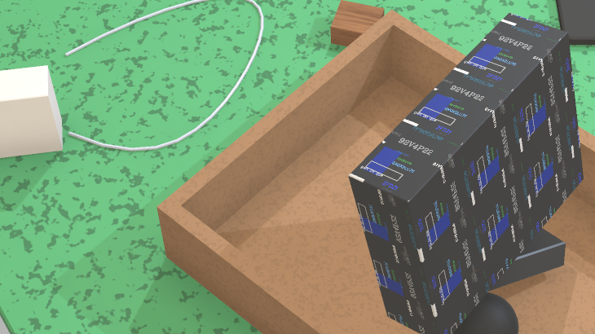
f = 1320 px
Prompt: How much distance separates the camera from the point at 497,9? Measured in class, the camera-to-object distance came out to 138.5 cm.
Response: 138.5 cm.

